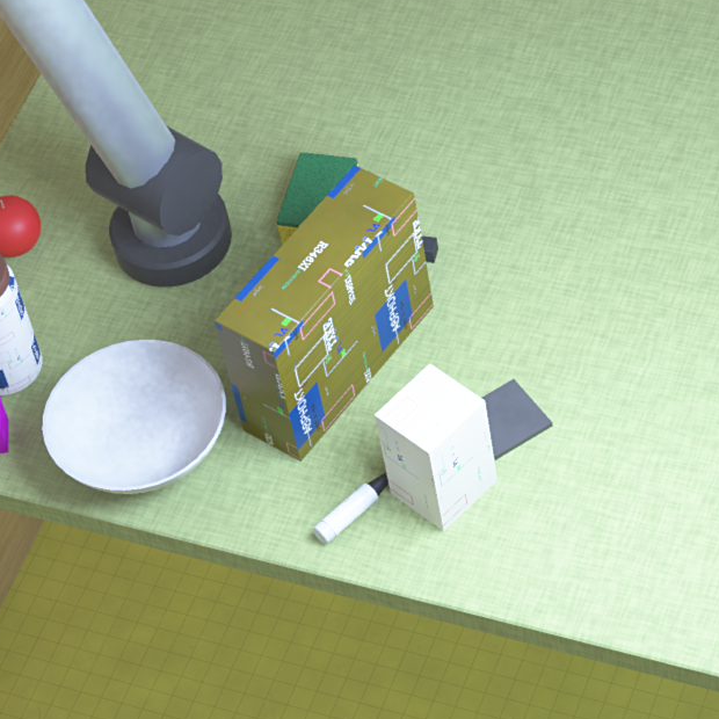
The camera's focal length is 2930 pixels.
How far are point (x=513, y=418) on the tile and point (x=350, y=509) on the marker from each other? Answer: My estimate is 0.6 ft.
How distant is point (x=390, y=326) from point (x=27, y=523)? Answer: ~3.5 ft
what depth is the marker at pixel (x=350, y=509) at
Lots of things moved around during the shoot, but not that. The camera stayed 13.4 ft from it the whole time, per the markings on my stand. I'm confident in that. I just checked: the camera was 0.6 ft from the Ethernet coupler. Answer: The depth is 13.4 ft.
